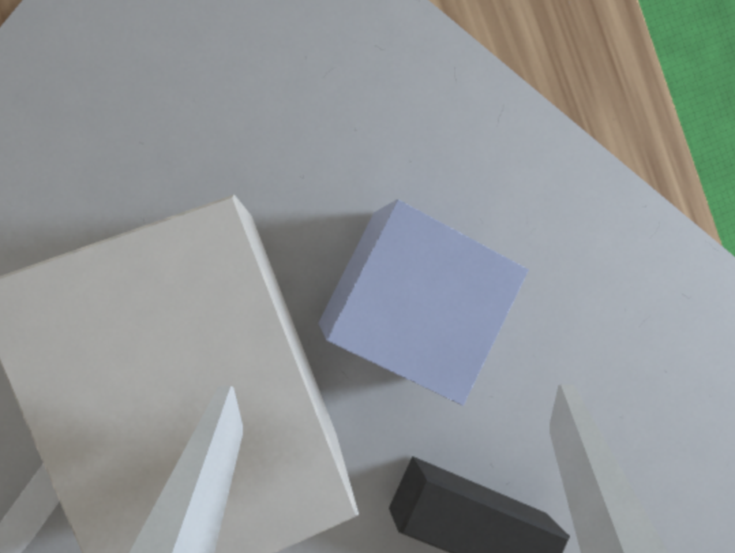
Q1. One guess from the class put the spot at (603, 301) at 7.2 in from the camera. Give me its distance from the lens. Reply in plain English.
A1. The spot at (603, 301) sits about 9.8 in away.

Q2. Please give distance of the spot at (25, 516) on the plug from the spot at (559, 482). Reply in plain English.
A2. About 8.4 in.

